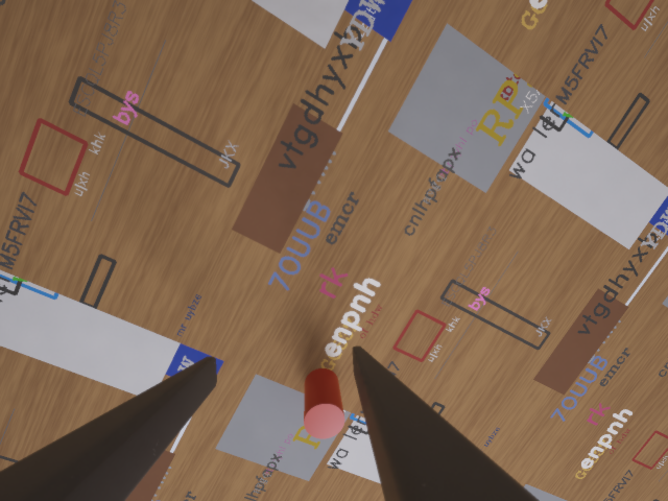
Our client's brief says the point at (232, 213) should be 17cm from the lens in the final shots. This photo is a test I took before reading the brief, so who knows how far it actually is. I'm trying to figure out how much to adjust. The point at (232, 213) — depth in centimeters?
13.4

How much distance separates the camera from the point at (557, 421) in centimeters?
17.8

